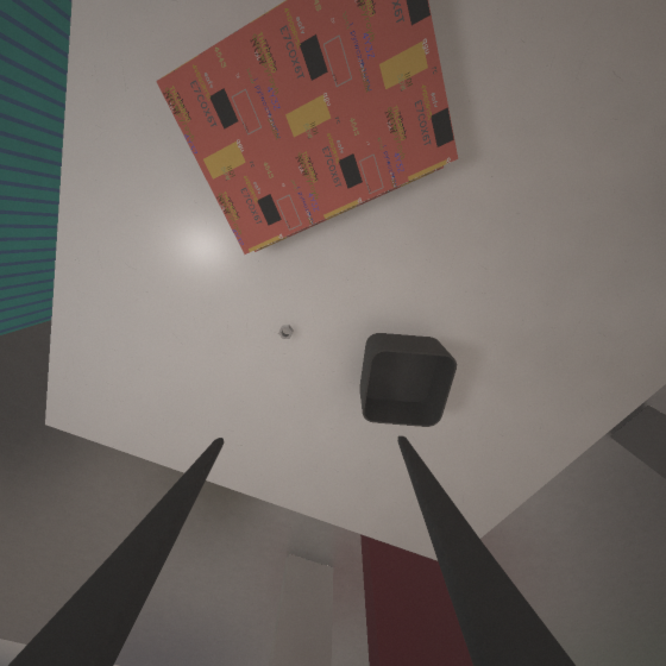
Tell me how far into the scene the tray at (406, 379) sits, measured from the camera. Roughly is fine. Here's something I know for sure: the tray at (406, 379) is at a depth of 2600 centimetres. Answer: That 2600 centimetres doesn't fit this picture. I'd estimate 34 centimetres.
